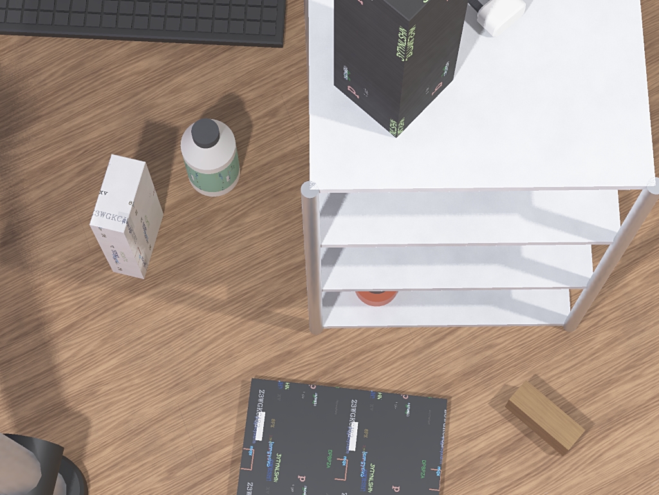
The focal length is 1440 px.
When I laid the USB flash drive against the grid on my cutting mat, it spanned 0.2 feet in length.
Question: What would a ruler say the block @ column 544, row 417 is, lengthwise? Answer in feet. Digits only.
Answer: 0.3

